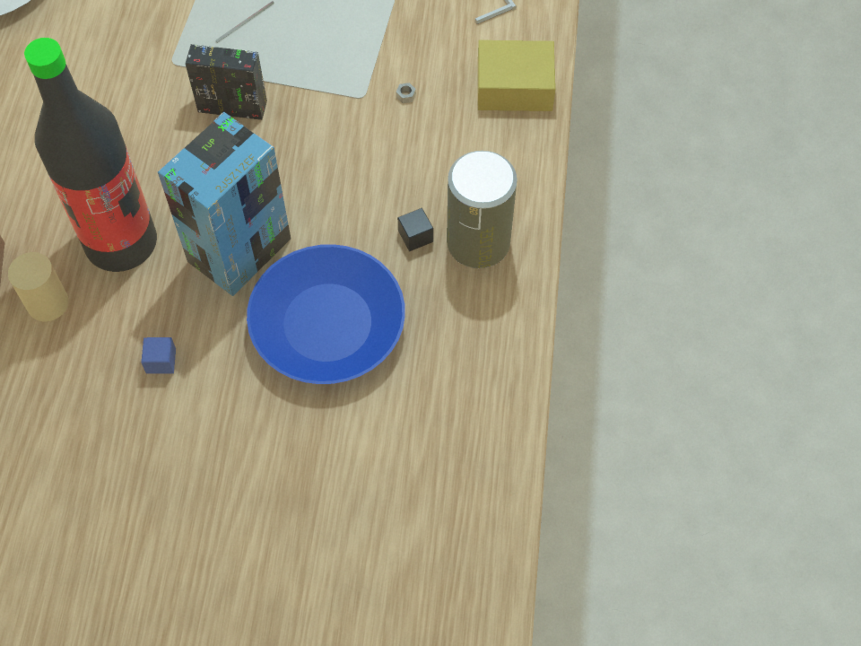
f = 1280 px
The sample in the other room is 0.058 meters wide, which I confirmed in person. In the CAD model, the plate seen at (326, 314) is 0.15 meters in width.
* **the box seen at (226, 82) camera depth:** 1.3 meters.
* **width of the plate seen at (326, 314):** 0.15 meters.
